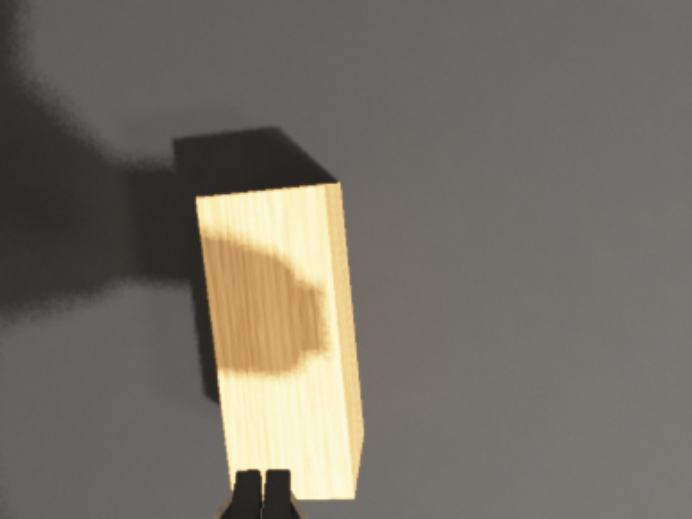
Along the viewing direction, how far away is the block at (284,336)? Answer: 0.209 m
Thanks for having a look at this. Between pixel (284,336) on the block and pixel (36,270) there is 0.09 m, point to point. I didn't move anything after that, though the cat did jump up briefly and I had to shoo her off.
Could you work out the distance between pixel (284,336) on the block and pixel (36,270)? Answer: 0.09 m
